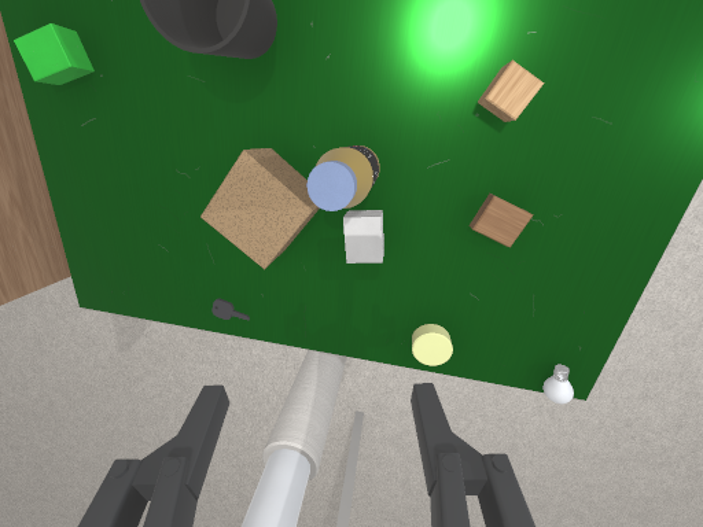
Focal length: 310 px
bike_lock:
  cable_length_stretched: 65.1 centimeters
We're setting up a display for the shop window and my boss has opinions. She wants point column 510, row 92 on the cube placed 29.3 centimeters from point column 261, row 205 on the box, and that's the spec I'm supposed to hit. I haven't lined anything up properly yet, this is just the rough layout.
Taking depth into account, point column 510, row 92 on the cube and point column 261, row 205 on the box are 22.7 centimeters apart.
